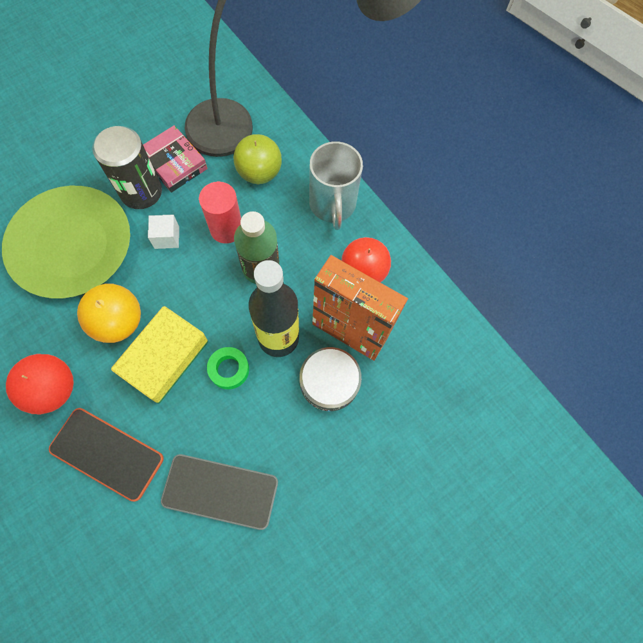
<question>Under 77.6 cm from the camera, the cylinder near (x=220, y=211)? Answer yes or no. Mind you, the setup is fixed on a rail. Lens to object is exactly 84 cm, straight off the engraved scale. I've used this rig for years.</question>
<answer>no</answer>
